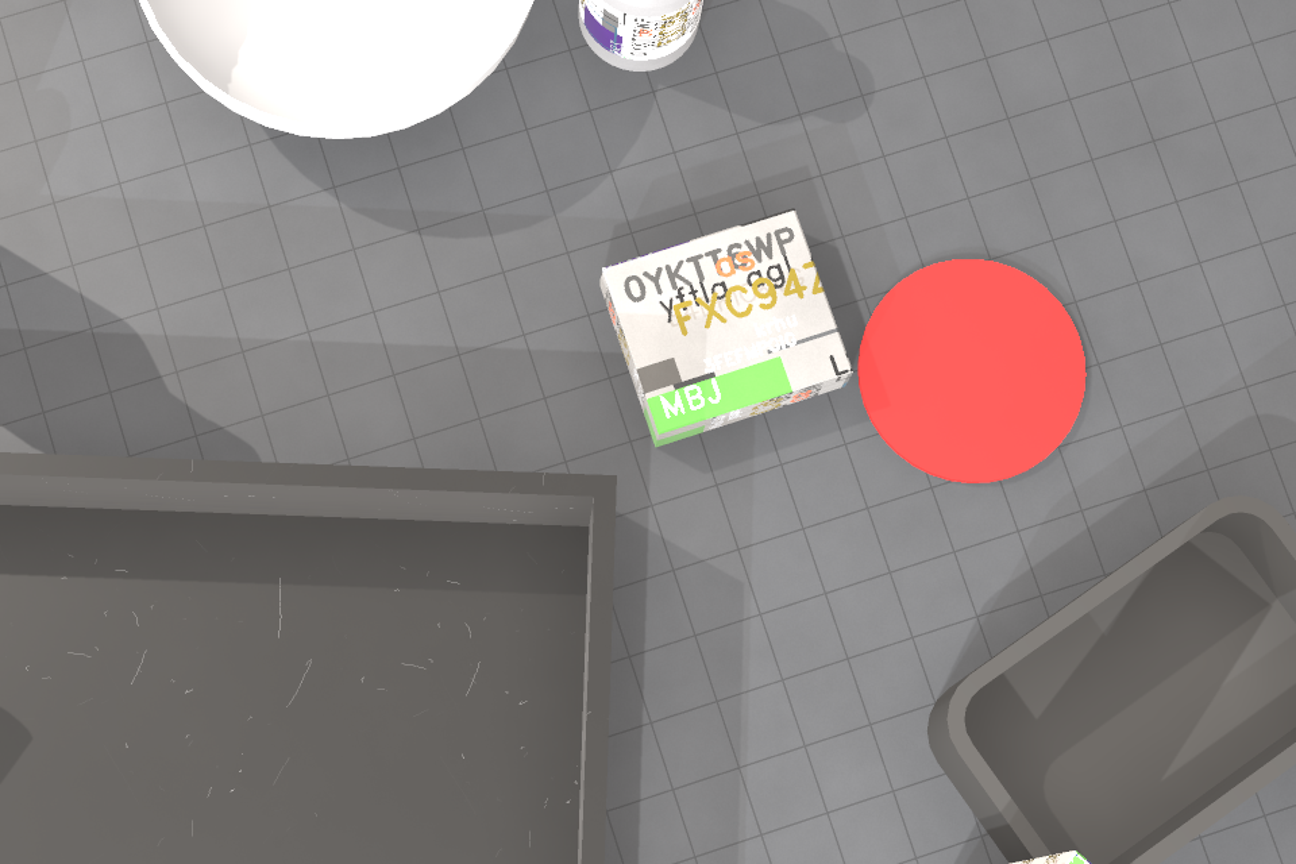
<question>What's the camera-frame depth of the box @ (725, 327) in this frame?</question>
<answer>1087 millimetres</answer>
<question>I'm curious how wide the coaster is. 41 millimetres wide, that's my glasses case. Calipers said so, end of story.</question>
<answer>97 millimetres</answer>
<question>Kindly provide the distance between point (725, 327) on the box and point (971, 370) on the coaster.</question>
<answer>110 millimetres</answer>
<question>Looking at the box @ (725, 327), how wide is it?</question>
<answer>88 millimetres</answer>
